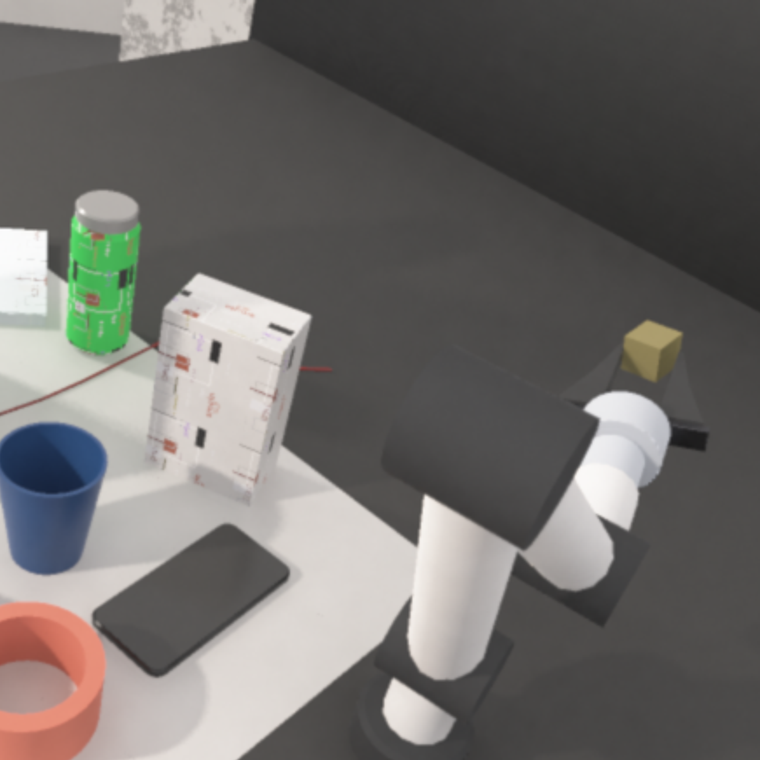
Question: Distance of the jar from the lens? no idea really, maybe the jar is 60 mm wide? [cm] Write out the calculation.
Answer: Actual span ≈ 5.8 cm
Edges: (70, 270), (135, 274)
Span in the image = √((135 - 70)² + (274 - 270)²) = 65 px
Focal length ≈ 1040 px
Distance = focal length × actual span / span in the image = 1040 × 5.8 / 65 = 92.8 cm
